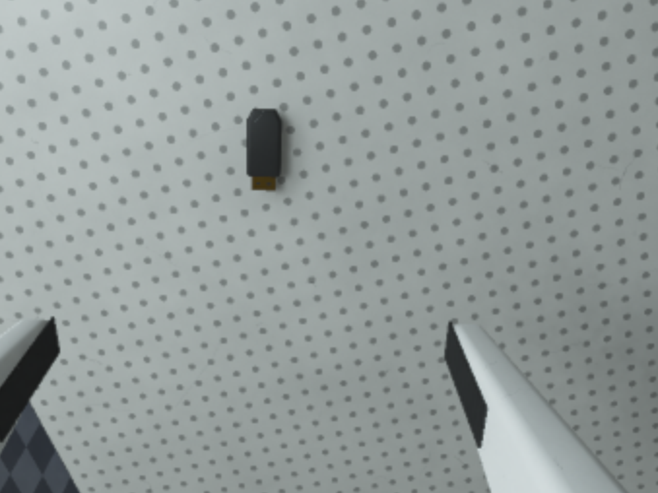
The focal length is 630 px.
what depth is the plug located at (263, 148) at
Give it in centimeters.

34.9 cm

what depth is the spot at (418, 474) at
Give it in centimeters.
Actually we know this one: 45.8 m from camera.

About 45.8 cm, going by the photo. Is 45.8 m a typo?

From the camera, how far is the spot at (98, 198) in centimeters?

36.6 cm

